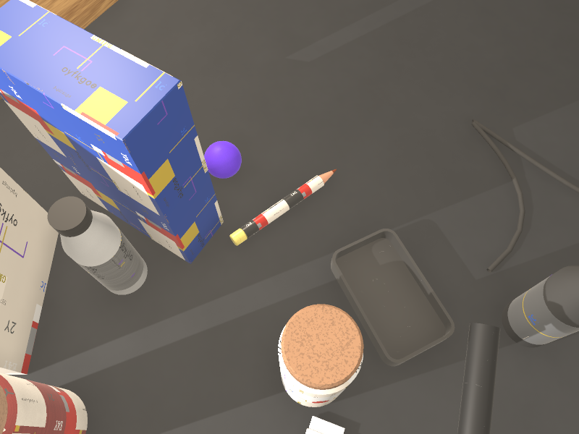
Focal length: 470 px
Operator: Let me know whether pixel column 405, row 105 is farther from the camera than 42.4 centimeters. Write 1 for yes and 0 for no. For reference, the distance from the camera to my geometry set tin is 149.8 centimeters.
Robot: 1
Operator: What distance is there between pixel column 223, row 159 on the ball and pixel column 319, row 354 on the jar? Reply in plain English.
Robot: Straight line: 26.8 centimeters.
